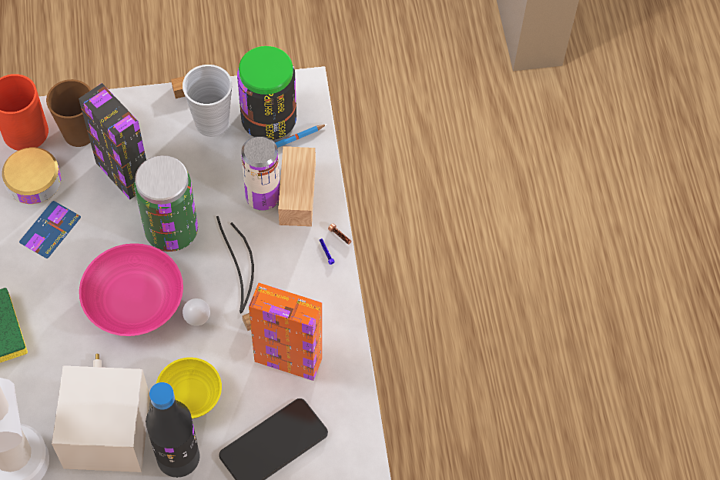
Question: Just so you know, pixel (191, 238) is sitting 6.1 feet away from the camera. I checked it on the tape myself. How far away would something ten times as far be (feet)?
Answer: 61 feet

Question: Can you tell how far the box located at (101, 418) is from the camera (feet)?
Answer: approximately 5.4 feet

